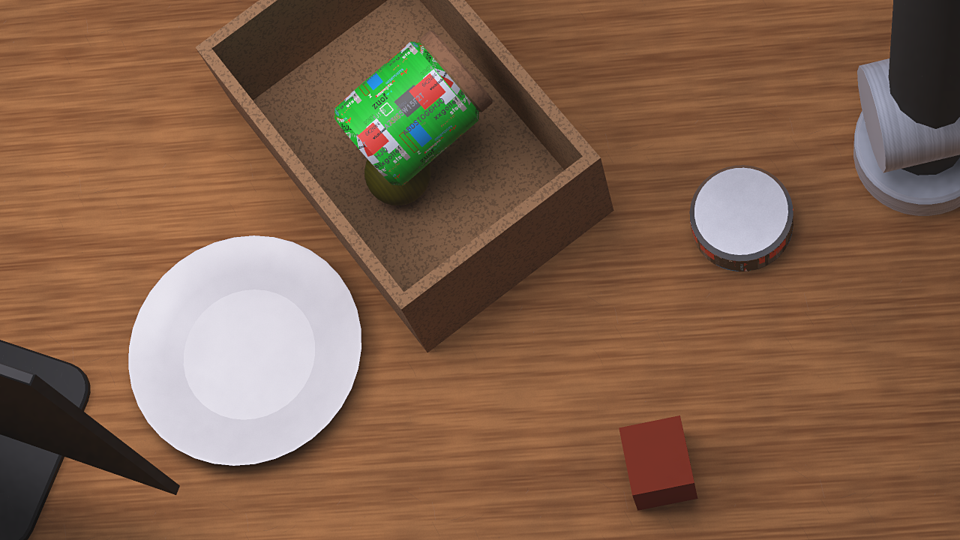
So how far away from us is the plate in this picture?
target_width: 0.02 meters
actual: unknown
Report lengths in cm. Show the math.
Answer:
Actual size ≈ 20.1 cm
Opposite edges: (155, 430), (334, 271)
Size in the image = √((334 - 155)² + (430 - 271)²) = 239 px
Focal length ≈ 2000 px
Distance from the camera = focal length × actual size / size in the image = 2000 × 20.1 / 239 = 168.2 cm
